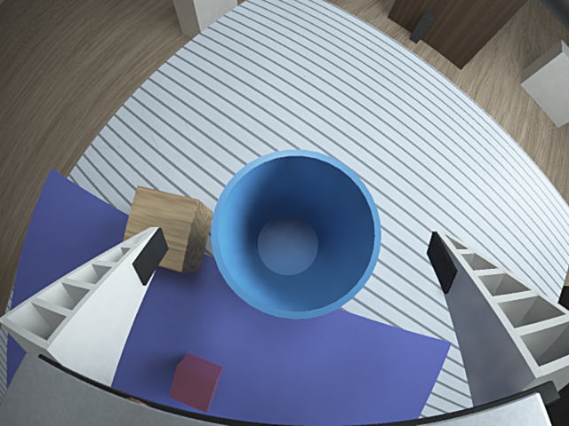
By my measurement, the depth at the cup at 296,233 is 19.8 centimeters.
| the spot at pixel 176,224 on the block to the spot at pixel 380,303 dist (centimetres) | 15.7 |
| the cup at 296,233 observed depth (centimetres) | 19.8 |
